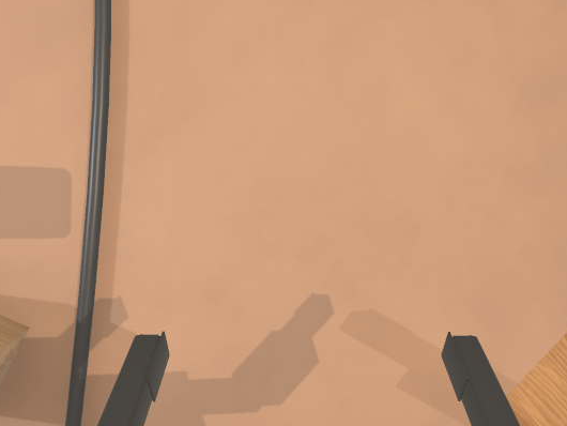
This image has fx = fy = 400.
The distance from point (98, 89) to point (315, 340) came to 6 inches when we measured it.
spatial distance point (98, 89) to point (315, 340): 6 inches.
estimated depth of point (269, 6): 7.4 inches.
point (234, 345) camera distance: 7.8 inches.
